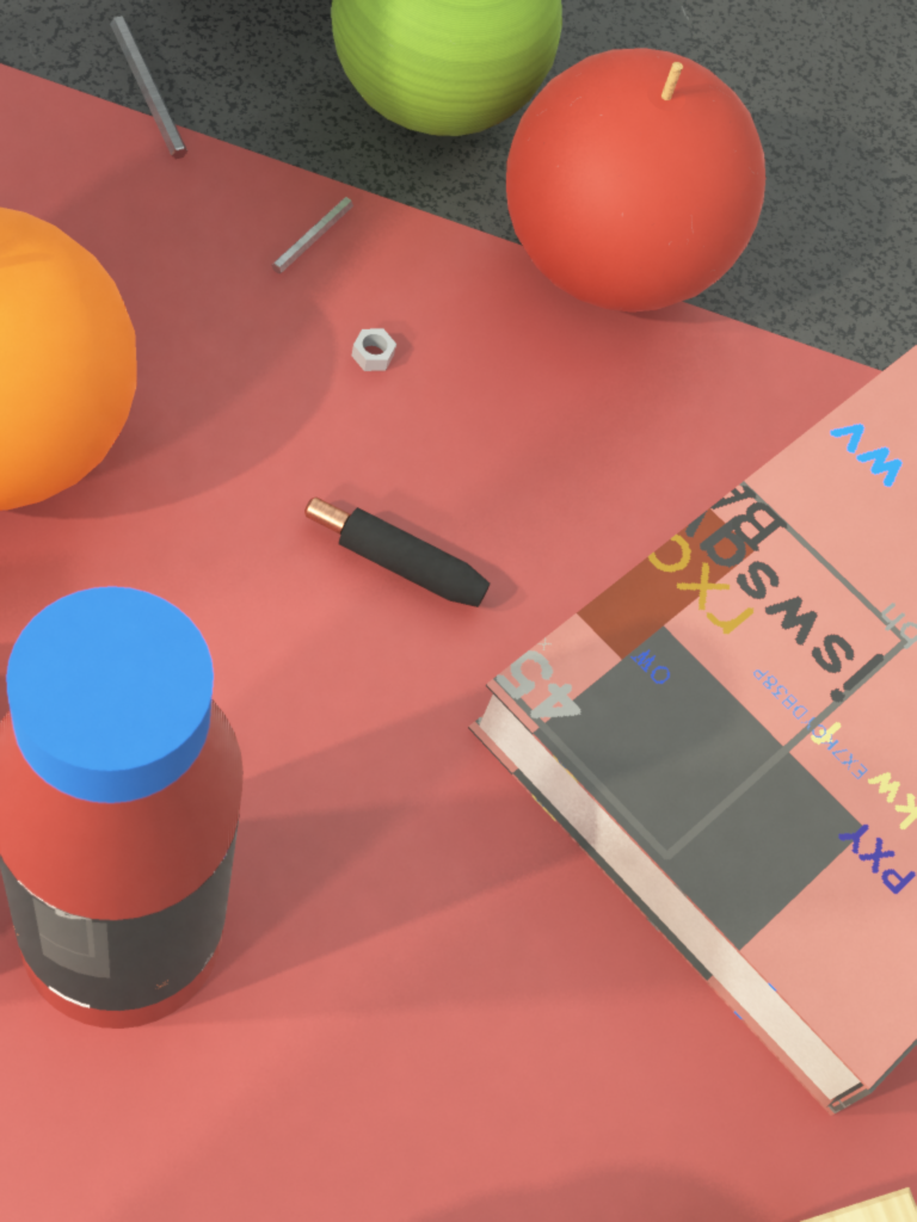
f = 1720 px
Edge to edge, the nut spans 0.011 m.
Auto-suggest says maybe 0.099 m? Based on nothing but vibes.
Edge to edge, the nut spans 0.011 m.
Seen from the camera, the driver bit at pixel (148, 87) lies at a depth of 0.467 m.
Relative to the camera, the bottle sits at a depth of 0.262 m.
